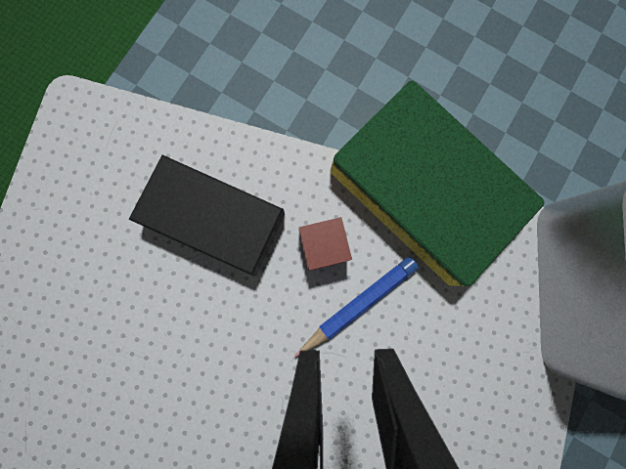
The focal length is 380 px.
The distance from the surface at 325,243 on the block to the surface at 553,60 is 206 mm.
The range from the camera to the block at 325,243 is 211 mm.
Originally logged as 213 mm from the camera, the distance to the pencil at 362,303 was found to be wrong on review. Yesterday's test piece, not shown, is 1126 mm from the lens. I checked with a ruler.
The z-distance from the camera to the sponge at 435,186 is 215 mm.
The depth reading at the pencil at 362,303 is 223 mm.
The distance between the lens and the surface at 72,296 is 227 mm.
